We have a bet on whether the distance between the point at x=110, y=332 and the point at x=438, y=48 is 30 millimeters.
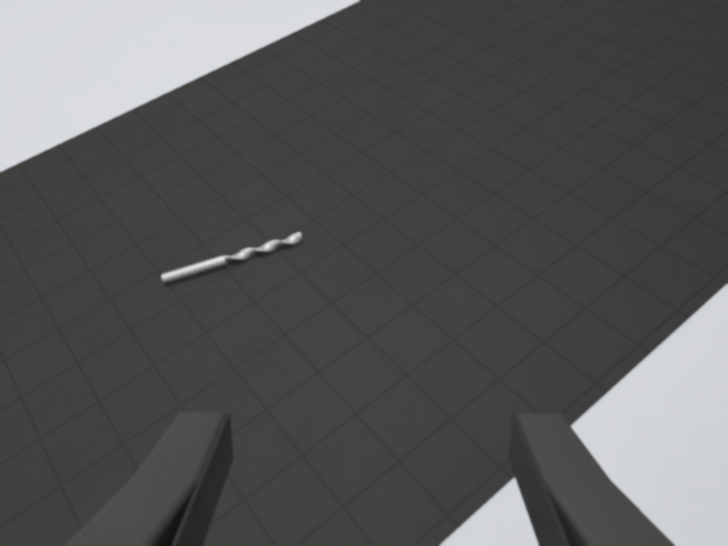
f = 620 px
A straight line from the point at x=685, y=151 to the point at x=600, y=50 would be 81 millimeters long.
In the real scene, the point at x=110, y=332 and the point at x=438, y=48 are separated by 210 millimeters, point to point.
